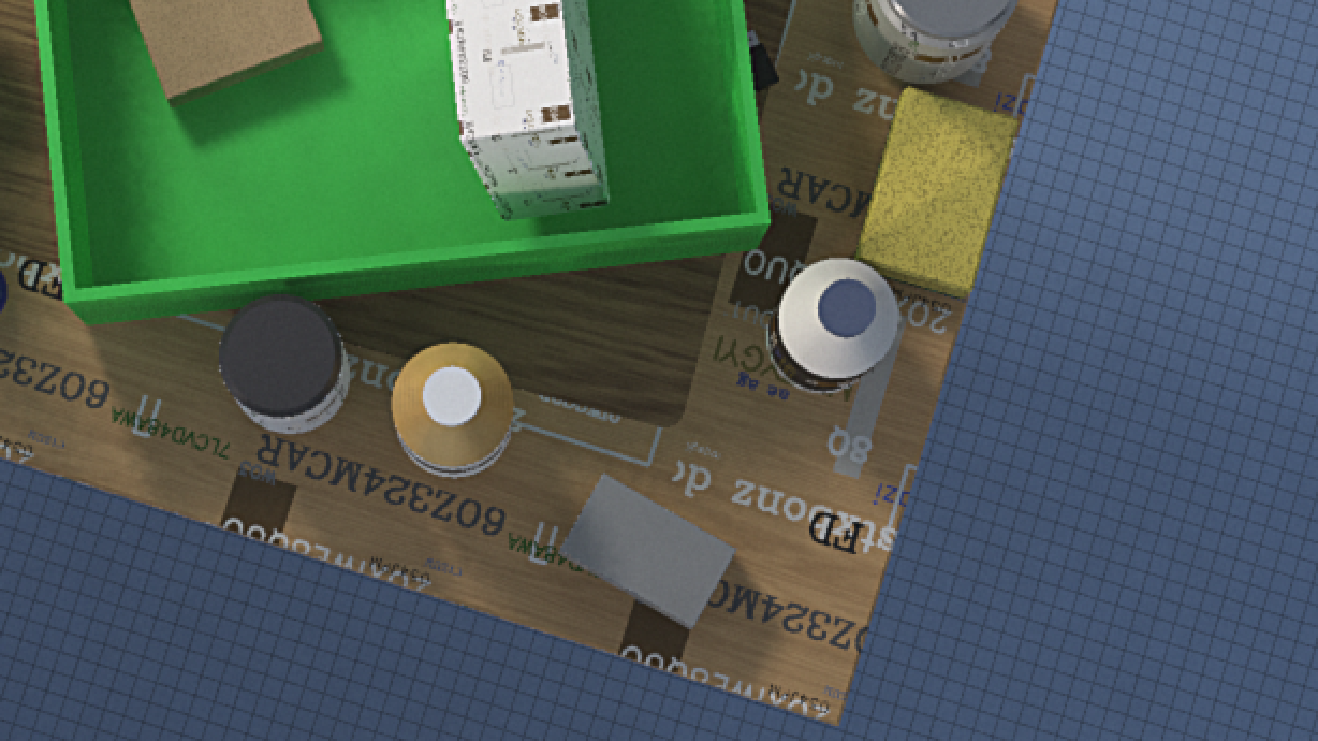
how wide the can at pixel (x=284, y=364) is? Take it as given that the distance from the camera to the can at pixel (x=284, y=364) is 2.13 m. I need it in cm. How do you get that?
Depth ~ 213.0 cm, as given
Opposite edges: (237, 314), (334, 411)
Size in pixels = sqrt((334 - 237)**2 + (411 - 314)**2) = 137 px
Focal length ~ 4000 px
True size = depth * size in pixels / focal length = 213.0 * 137 / 4000 = 7.3 cm
